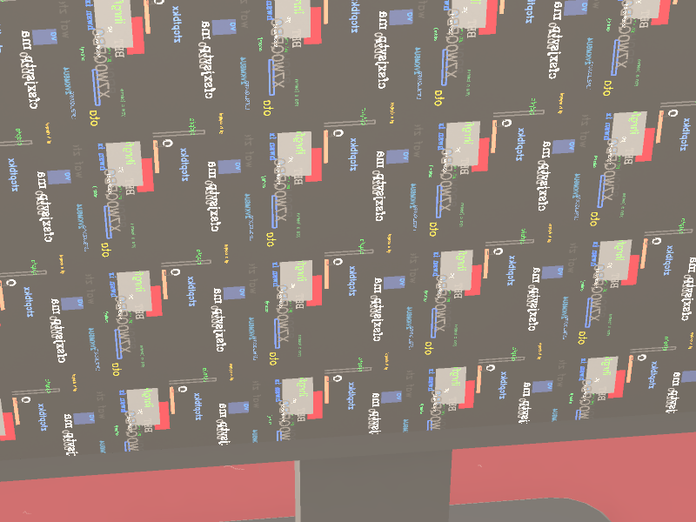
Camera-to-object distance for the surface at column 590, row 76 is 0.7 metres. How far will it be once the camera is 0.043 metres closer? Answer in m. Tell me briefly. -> That comes to 0.657 metres.
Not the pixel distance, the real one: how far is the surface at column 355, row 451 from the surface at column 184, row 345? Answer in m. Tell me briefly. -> Straight line: 0.084 metres.
